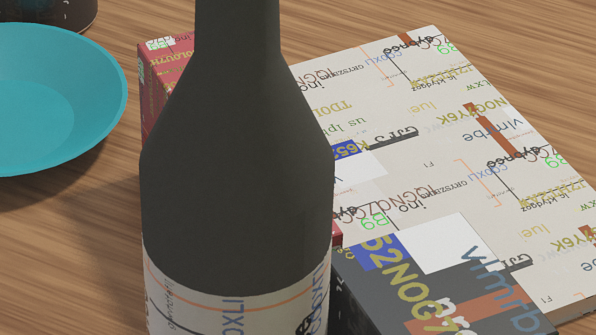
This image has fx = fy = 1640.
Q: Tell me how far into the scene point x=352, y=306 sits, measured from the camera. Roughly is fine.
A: 67 cm
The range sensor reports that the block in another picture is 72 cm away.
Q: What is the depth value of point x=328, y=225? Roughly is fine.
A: 64 cm
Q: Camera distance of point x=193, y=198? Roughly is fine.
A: 61 cm
